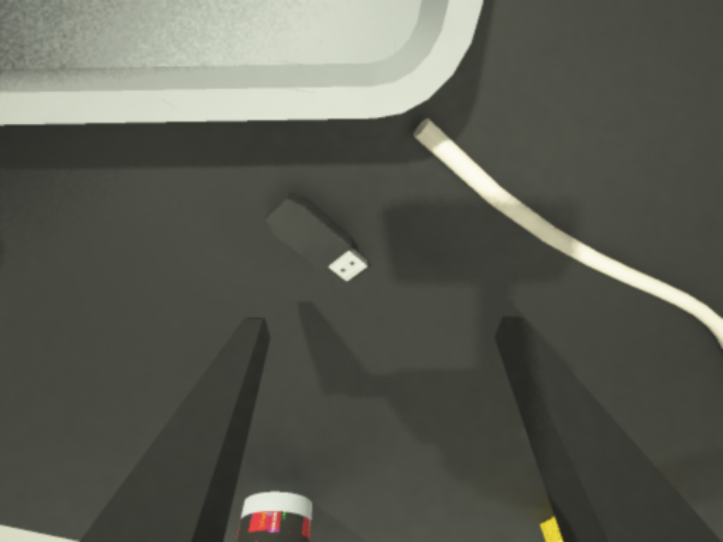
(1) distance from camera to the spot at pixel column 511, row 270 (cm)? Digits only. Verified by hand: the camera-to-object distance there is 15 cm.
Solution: 15
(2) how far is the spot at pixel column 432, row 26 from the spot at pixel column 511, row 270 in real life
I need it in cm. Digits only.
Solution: 10.7
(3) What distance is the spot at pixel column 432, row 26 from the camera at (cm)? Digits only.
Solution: 7.3
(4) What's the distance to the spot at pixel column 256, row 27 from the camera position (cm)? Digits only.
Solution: 9.1
